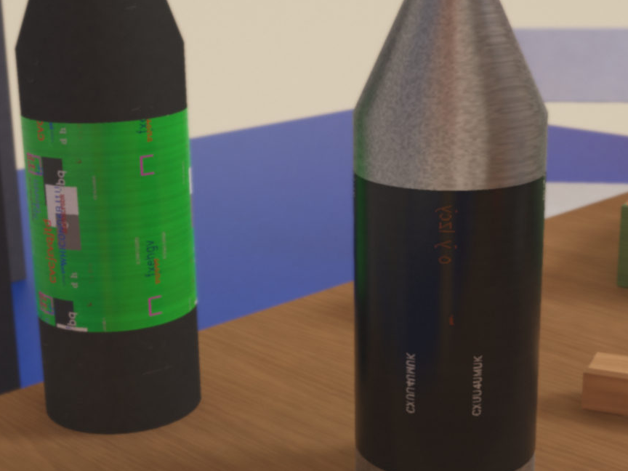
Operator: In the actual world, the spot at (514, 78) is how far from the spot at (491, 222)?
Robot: approx 0.041 metres
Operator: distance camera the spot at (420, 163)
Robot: Roughly 0.318 metres from the viewpoint.
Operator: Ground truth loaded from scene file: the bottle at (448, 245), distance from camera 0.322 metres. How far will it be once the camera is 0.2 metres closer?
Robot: Going by the figure you gave, it's 0.122 metres.
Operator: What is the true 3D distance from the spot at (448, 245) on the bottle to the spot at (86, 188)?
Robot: Straight line: 0.135 metres.
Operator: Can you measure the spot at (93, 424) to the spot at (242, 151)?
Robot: I get 5.209 metres.
